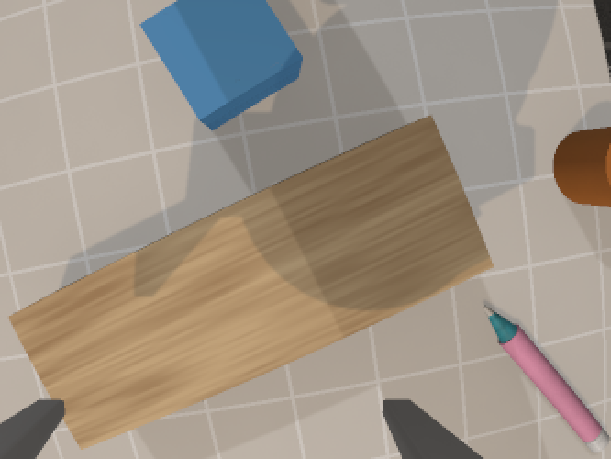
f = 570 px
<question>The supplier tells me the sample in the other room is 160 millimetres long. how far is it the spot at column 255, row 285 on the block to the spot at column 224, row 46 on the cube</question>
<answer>81 millimetres</answer>
